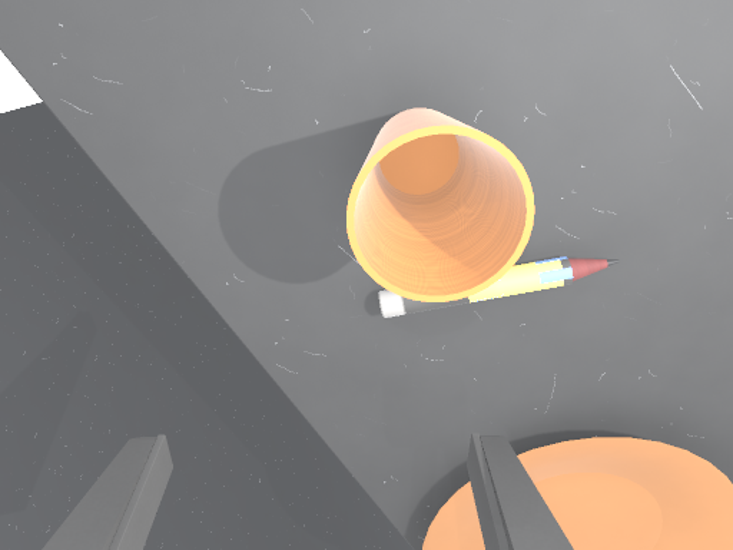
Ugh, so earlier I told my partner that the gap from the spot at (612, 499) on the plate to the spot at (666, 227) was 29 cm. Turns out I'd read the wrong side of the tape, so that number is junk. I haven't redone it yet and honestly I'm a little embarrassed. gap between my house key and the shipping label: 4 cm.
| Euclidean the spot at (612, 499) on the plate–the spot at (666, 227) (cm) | 23 |
